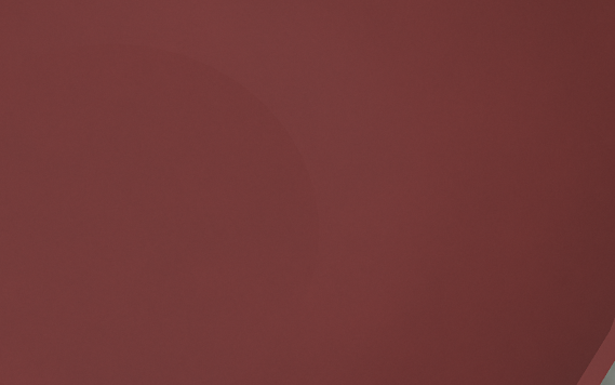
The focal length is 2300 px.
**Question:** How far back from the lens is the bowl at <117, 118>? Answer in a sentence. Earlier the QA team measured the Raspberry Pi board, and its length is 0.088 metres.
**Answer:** The distance from the camera to the bowl at <117, 118> is 0.426 metres.

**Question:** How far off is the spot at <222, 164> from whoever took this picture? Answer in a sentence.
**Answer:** The z-distance from the camera to the spot at <222, 164> is 0.424 metres.

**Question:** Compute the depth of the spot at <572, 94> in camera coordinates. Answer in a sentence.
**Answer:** The z-distance from the camera to the spot at <572, 94> is 0.398 metres.

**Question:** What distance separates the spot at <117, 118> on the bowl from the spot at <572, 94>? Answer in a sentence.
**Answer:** A string stretched from the spot at <117, 118> on the bowl to the spot at <572, 94> would measure 0.085 metres.

